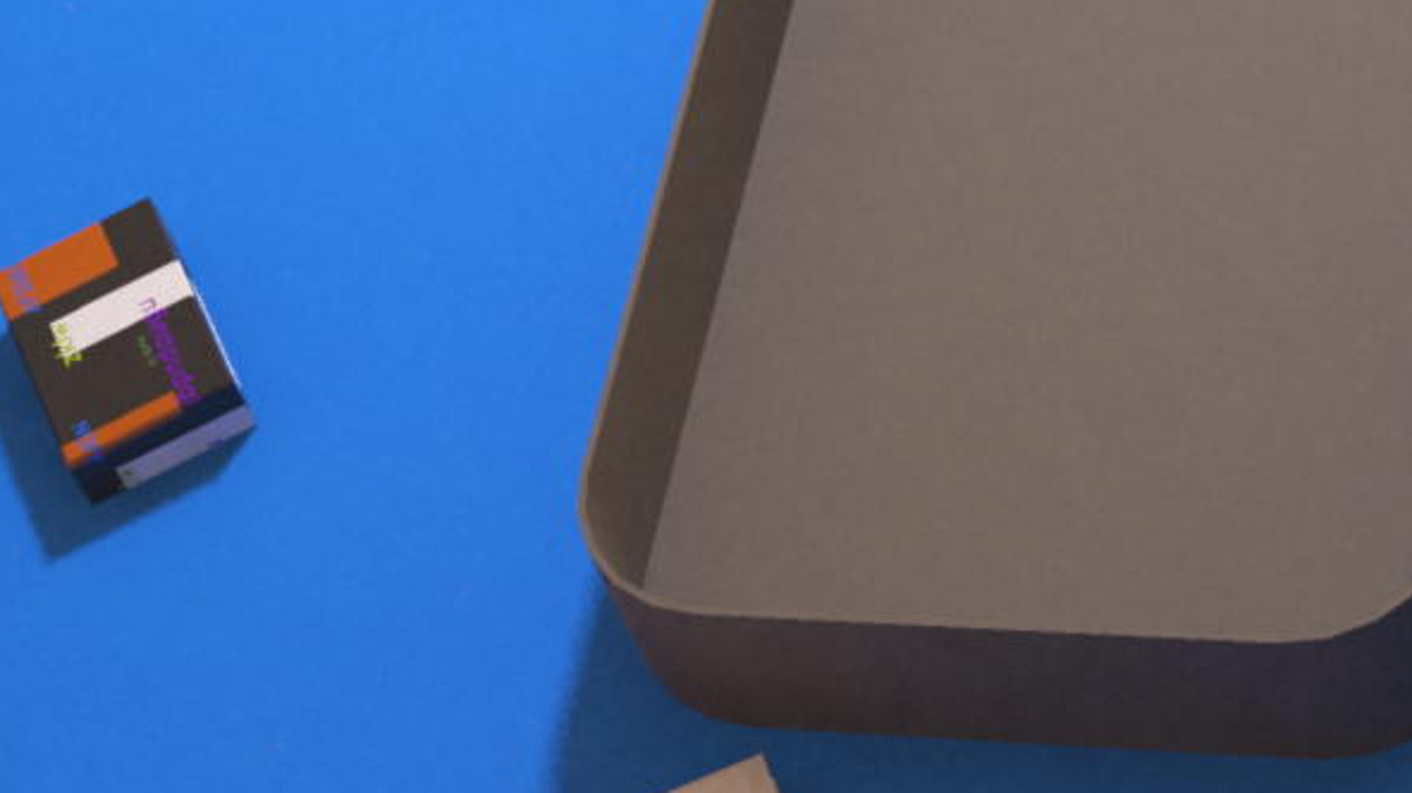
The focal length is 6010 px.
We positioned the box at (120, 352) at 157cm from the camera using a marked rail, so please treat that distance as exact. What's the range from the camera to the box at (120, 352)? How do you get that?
Depth = 157.0 cm (from the question)
So the depth is 157.0 cm.
